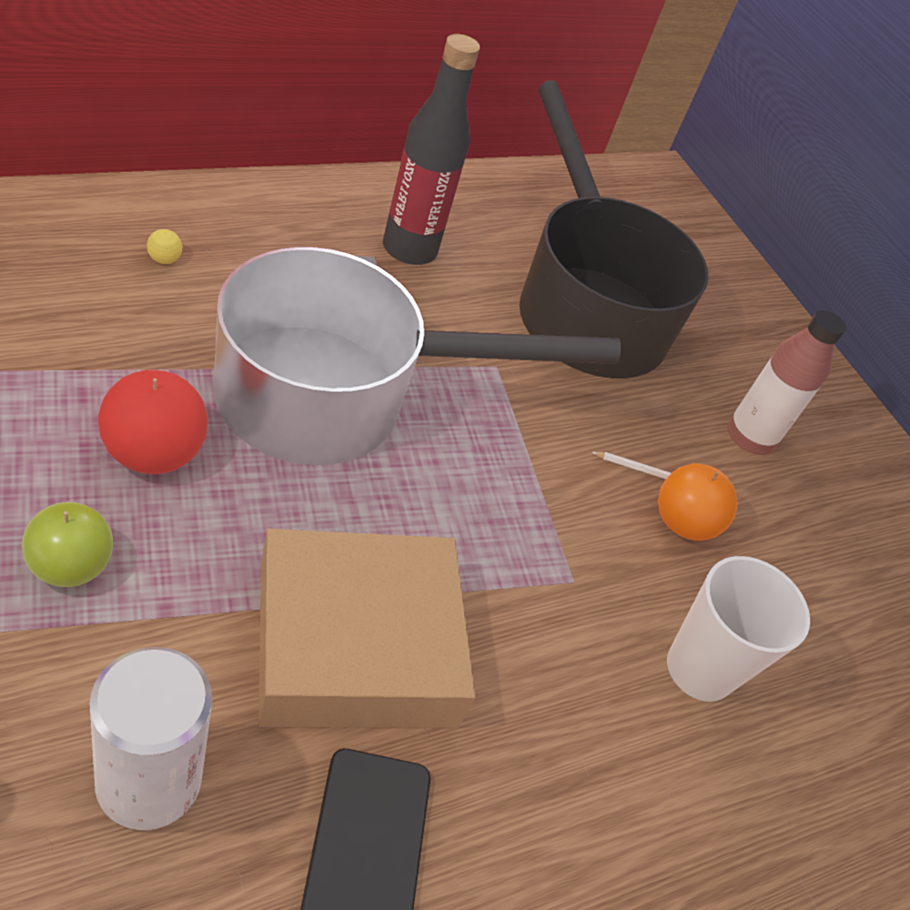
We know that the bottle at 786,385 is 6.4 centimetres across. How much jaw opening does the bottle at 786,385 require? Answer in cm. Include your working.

Actual span ~ 6.4 cm (given)
So the width is 6.4 cm.
